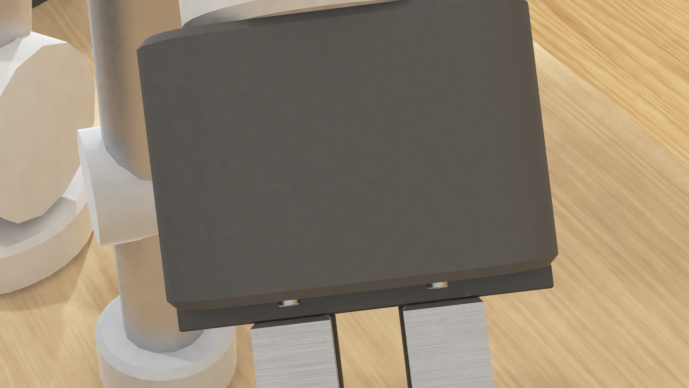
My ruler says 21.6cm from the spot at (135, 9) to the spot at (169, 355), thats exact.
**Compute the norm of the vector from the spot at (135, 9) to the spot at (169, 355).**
21.6cm

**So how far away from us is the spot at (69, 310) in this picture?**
Around 74cm

